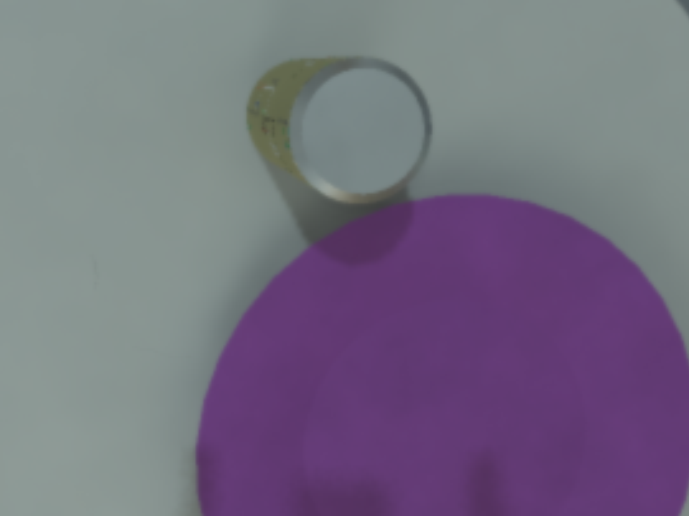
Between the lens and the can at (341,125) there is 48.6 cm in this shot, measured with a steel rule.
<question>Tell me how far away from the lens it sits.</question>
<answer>48.6 cm</answer>
